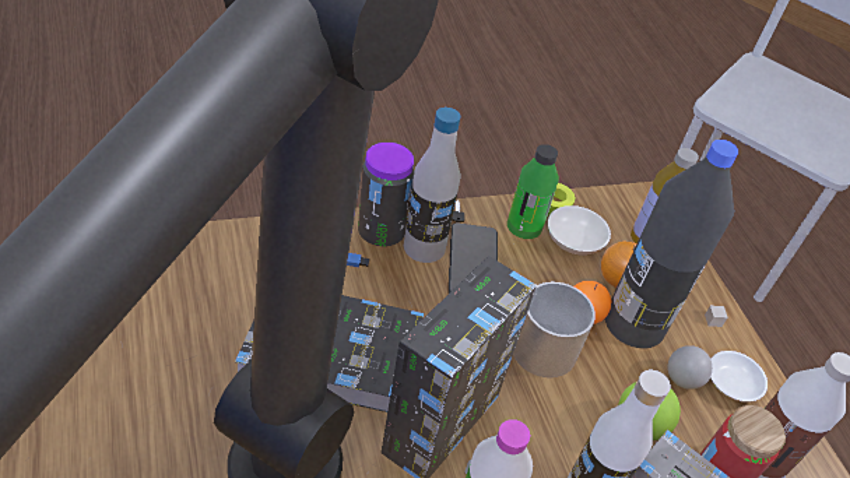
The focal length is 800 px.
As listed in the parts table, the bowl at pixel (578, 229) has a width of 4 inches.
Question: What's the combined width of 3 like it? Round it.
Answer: That comes to 12 inches.

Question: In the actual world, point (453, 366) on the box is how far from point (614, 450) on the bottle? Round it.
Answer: Straight line: 8 inches.

